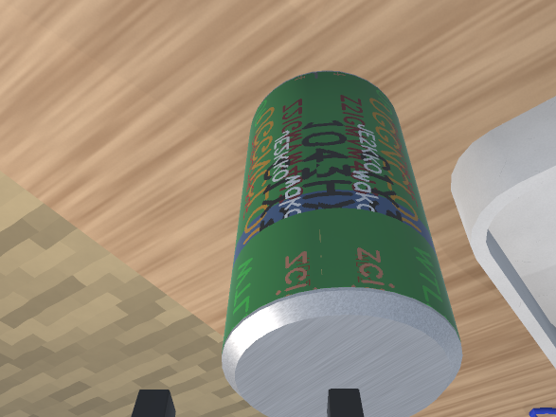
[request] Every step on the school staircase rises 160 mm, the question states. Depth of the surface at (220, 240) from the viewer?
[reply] About 277 mm.
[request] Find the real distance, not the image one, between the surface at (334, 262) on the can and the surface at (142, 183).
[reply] About 151 mm.
